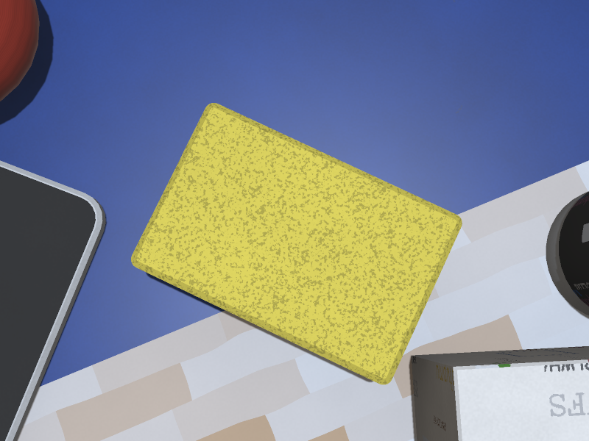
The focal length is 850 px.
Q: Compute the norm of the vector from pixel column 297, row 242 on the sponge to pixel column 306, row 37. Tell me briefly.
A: Roughly 8.9 cm.
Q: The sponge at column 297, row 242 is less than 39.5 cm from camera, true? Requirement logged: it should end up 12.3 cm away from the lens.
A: yes
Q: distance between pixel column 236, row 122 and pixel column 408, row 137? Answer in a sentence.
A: It comes to 7.2 cm.
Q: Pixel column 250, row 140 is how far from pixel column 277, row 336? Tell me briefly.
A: Around 7.3 cm, point to point.
